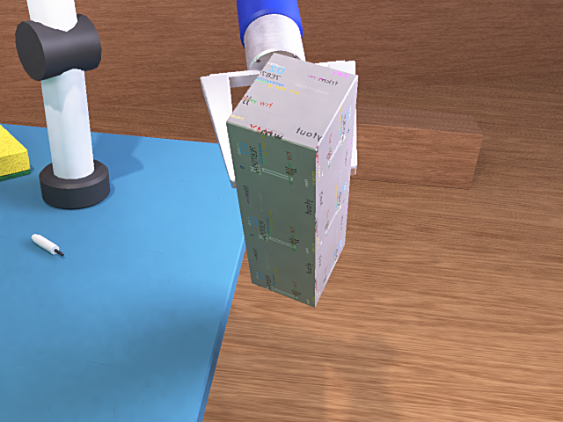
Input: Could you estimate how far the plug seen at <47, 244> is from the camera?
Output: 65.9 cm
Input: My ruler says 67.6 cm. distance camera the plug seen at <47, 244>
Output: 67.6 cm
